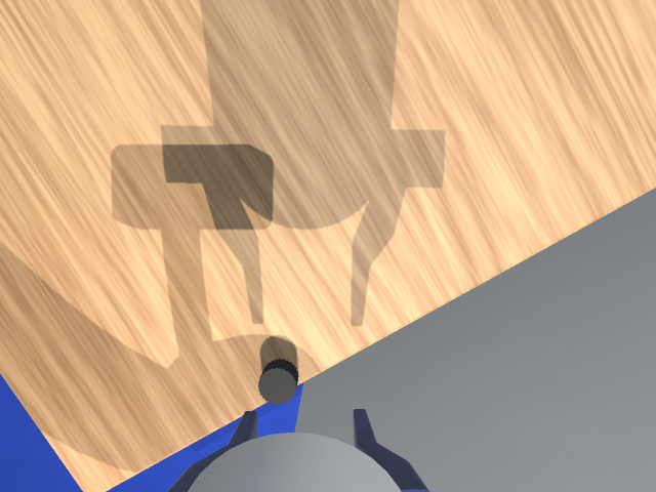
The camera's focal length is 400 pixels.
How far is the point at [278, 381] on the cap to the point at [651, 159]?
The point at [278, 381] on the cap and the point at [651, 159] are 20.1 centimeters apart.
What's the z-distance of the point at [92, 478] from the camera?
The scene depth at the point at [92, 478] is 20.9 centimeters.
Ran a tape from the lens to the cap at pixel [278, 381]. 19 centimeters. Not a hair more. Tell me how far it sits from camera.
The range from the camera to the cap at pixel [278, 381] is 19 centimeters.
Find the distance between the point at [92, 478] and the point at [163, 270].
The distance from the point at [92, 478] to the point at [163, 270] is 12 centimeters.
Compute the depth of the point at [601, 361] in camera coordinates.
The distance between the lens and the point at [601, 361] is 35 centimeters.
